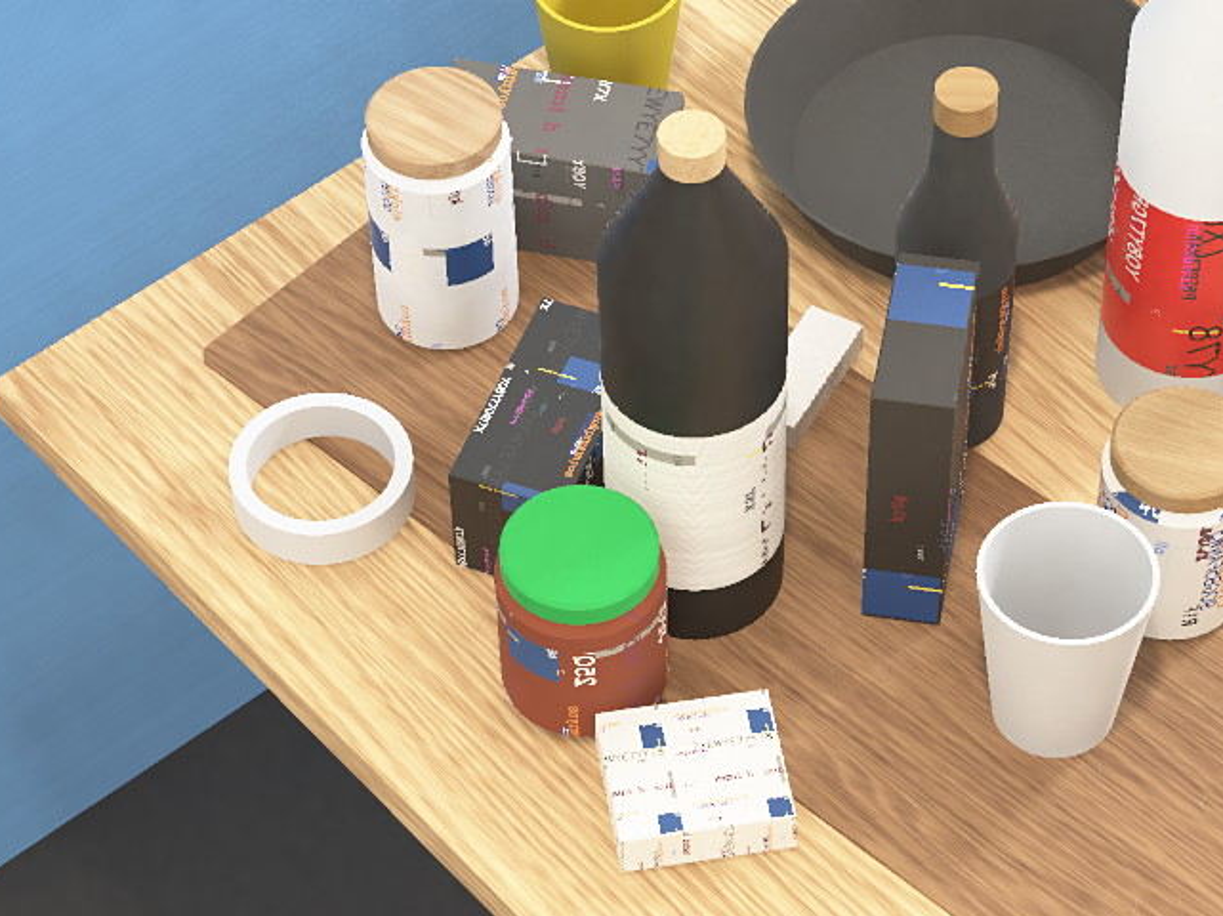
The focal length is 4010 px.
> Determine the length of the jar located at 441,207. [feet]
0.5 feet.
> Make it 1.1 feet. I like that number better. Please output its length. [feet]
0.5 feet.
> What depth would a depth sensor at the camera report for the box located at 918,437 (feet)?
6.1 feet.
